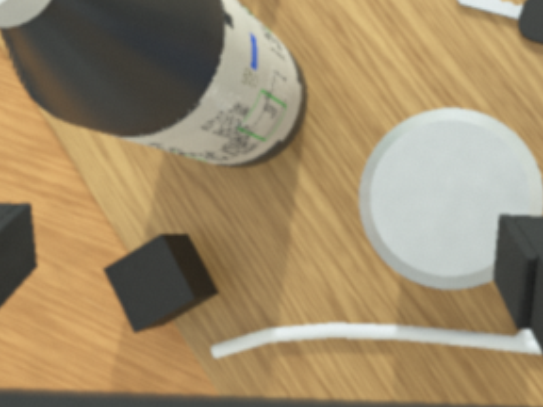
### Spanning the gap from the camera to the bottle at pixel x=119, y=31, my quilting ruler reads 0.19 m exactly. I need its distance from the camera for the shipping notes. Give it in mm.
190 mm, as you mentioned.

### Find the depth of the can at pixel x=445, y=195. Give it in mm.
195 mm from the camera.

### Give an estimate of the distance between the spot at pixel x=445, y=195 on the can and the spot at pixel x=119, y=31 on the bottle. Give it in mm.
I get 91 mm.

